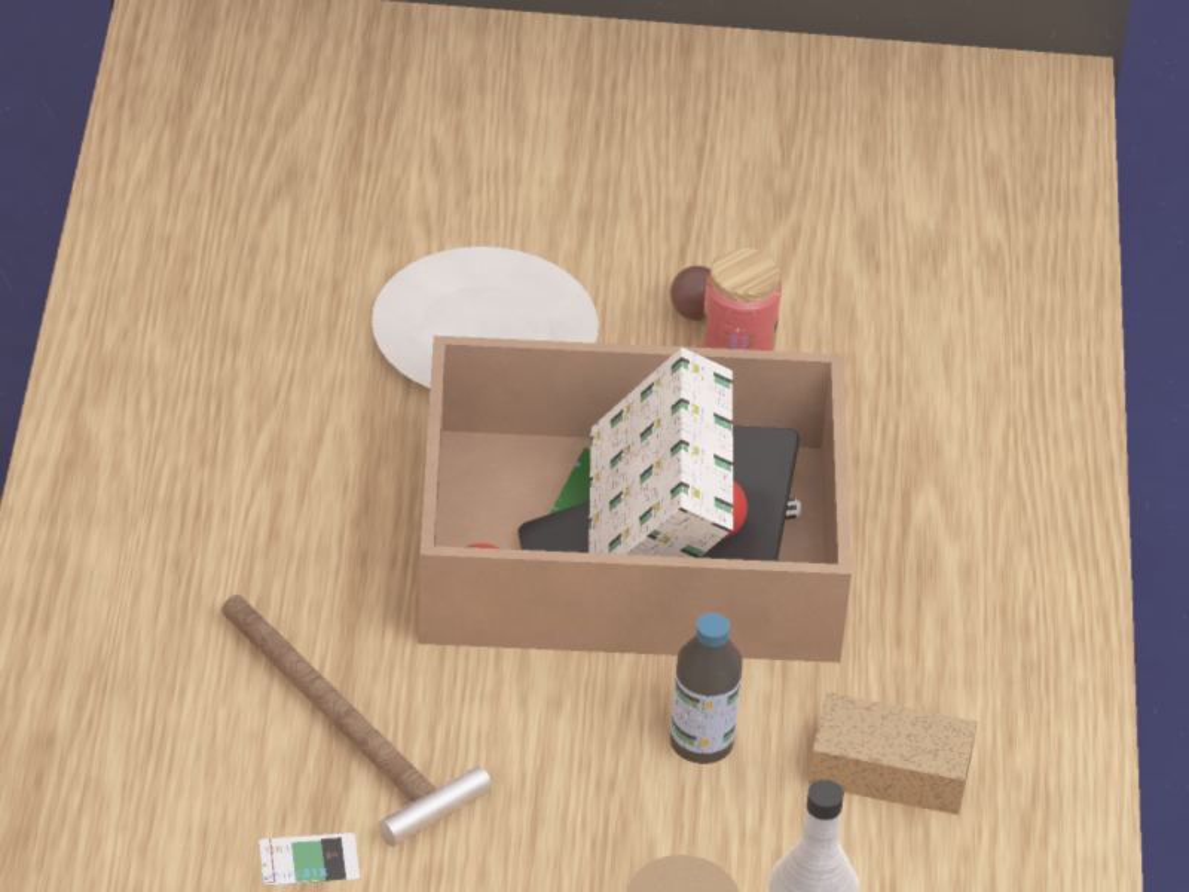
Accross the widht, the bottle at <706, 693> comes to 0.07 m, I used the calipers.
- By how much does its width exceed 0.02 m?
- It works out to 0.05 m.
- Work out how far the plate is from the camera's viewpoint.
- That's 5.44 m.
